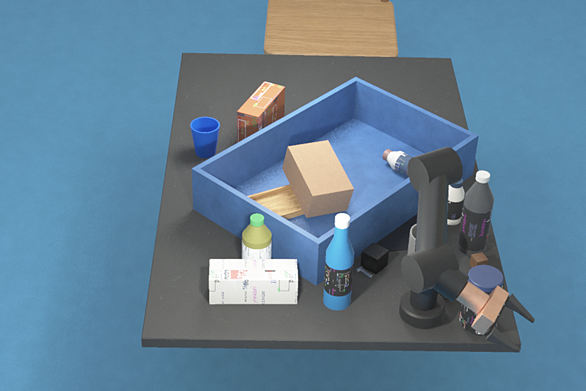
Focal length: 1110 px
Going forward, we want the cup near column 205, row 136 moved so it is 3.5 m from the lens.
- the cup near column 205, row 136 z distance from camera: 2.8 m
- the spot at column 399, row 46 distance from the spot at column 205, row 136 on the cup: 2 m
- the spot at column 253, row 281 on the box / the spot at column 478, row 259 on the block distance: 0.5 m
